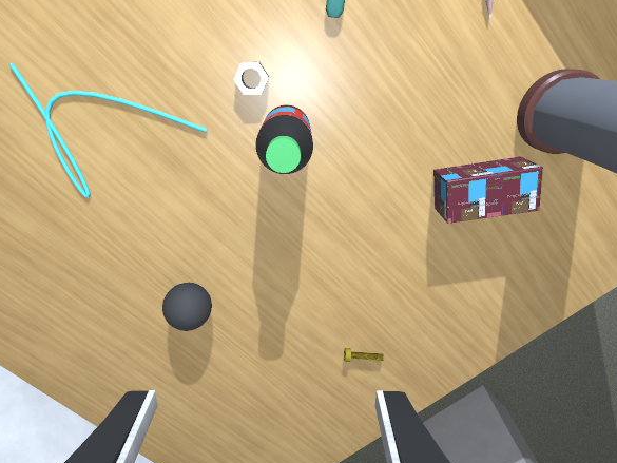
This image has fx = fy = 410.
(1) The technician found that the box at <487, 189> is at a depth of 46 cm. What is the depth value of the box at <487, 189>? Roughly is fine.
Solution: It's 46 cm away.
